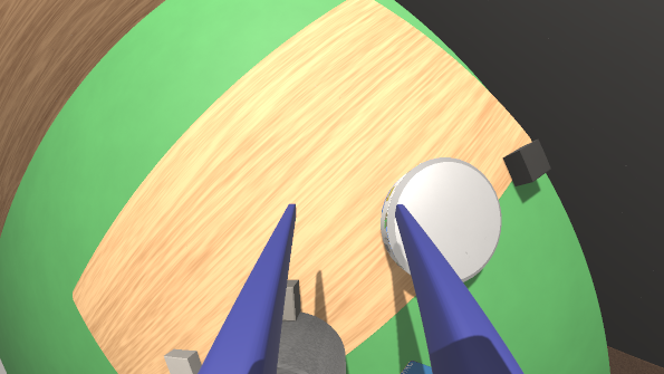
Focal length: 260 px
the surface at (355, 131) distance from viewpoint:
19.7 cm
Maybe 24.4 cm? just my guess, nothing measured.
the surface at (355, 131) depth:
19.7 cm
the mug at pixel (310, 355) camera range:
11.9 cm
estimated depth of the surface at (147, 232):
19.2 cm
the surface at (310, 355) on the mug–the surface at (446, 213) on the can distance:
11.6 cm
